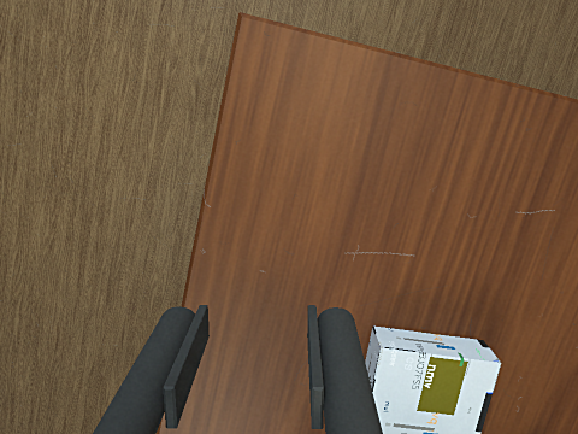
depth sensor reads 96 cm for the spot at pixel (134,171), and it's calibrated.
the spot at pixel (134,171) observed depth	96 cm
